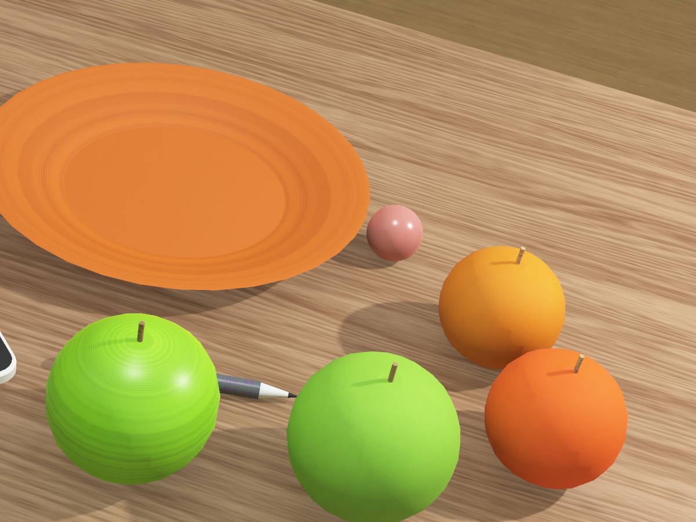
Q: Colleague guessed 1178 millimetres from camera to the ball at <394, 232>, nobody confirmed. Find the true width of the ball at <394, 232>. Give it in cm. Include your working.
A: Distance from the camera ≈ 68.3 cm
Edges: (366, 233), (422, 233)
Span in pixels = 422 - 366 = 56 px
Focal length ≈ 1170 px
Physical span = distance from the camera * span in pixels / focal length = 68.3 * 56 / 1170 = 3.3 cm
